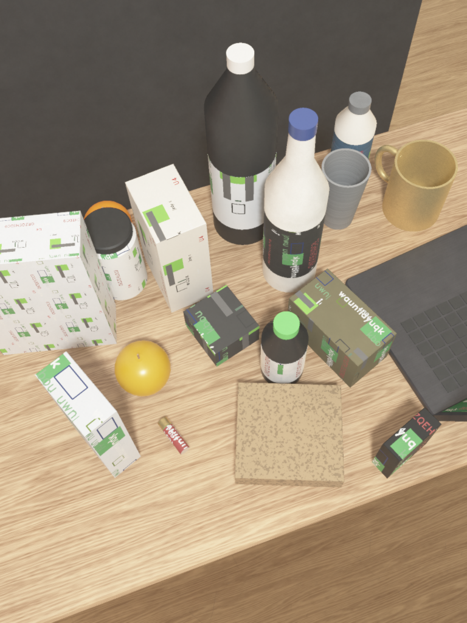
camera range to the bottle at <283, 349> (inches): 31.4
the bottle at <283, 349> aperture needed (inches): 2.1
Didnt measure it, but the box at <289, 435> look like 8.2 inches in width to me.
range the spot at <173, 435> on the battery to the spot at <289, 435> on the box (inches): 5.7
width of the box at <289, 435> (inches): 5
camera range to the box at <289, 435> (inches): 32.4
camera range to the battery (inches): 33.3
